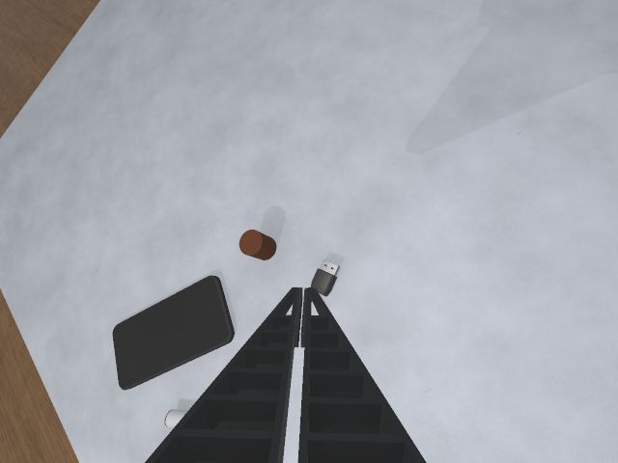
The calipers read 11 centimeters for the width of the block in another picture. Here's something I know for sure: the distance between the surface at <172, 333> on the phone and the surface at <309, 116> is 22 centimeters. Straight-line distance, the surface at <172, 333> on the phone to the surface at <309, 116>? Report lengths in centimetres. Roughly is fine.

It comes to 22 centimeters.

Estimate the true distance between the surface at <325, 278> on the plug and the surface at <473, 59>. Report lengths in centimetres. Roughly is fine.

20 centimeters

